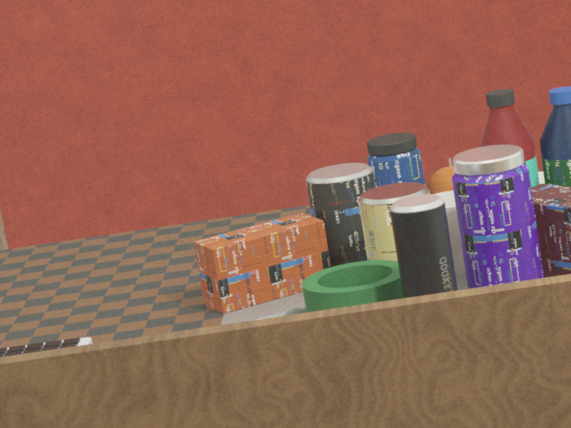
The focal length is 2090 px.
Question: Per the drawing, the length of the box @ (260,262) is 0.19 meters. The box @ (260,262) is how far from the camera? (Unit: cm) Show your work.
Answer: Real span = 19.0 cm (your figure)
Opposite edges: (200, 279), (327, 246)
Apparent span = √((327 − 200)² + (279 − 246)²) = 131 px
Distance from the camera = focal length × real span ÷ apparent span = 2090 × 19.0 ÷ 131 = 303.1 cm
